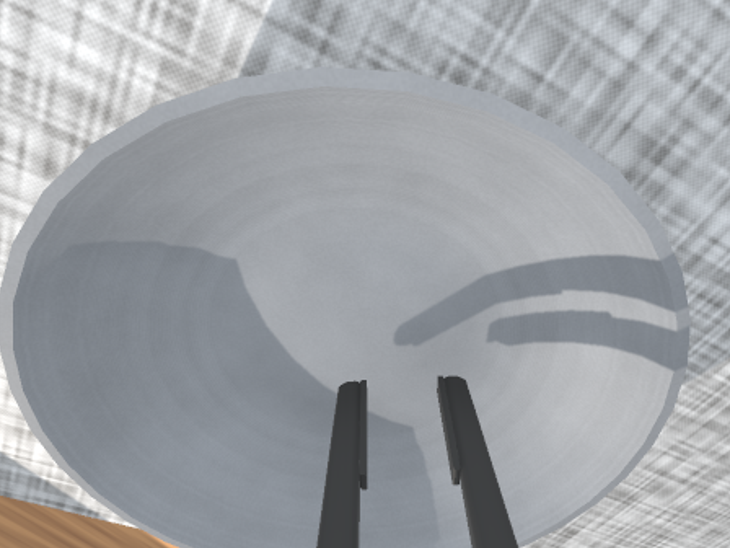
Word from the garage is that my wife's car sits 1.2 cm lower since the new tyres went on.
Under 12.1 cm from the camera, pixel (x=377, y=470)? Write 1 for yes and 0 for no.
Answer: 0
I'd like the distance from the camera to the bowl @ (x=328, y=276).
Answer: 13.3 cm
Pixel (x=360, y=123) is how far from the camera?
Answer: 9.1 cm
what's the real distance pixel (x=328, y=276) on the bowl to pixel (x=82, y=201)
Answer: 6.4 cm
